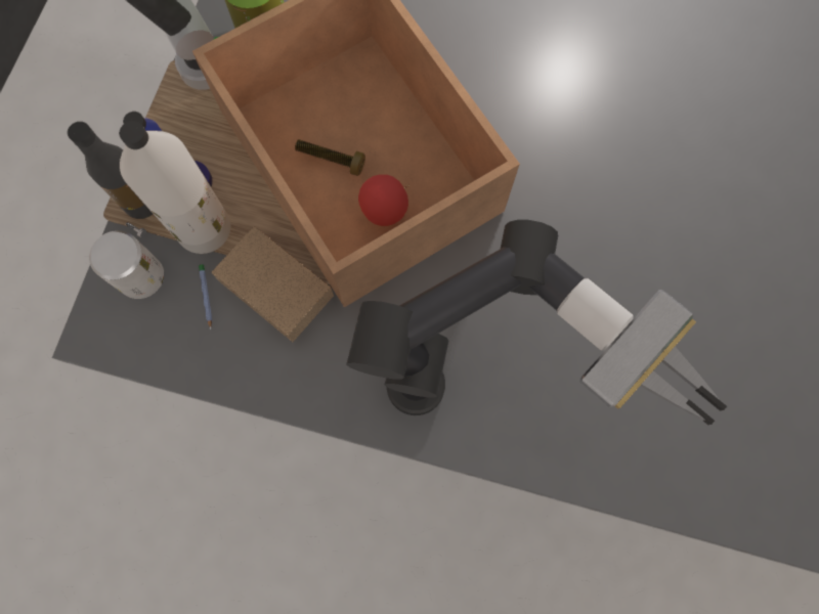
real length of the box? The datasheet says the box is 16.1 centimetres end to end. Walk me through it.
Real span ≈ 16.1 cm (as stated)
There's nothing to calculate: the length is 16.1 cm.
